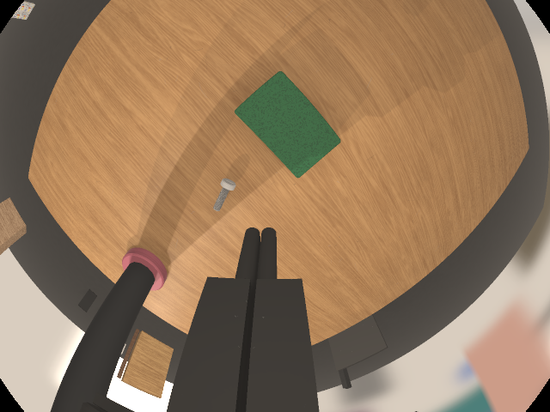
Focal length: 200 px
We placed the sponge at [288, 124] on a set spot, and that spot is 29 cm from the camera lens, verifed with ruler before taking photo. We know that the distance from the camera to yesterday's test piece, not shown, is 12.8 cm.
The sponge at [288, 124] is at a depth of 29 cm.
